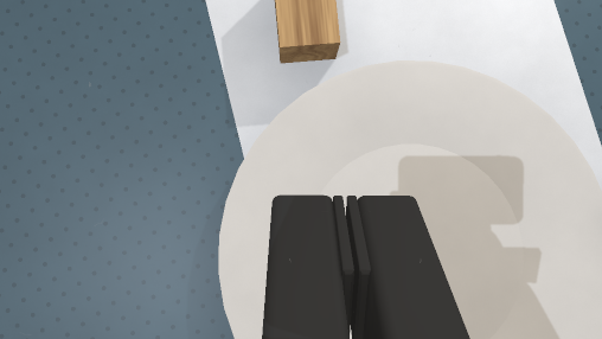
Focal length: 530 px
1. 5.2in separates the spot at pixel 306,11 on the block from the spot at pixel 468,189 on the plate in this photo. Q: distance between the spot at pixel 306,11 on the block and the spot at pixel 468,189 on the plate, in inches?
5.2in
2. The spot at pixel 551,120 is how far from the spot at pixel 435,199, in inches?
3in
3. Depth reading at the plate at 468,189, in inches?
11.6in
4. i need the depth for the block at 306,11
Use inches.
11in
